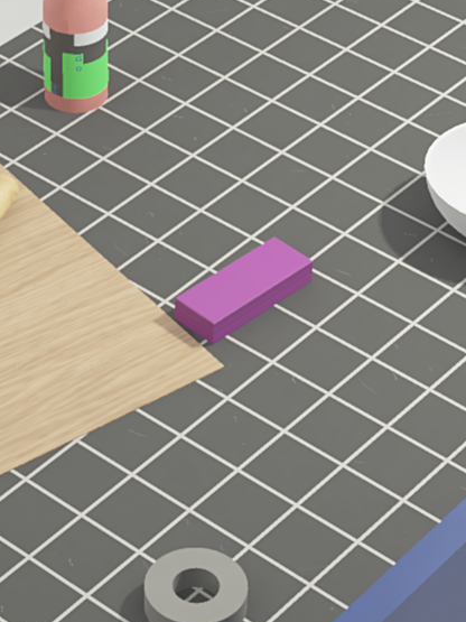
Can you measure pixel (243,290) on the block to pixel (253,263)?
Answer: 0.03m.
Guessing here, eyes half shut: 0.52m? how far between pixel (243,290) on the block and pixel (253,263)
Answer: 0.03m.
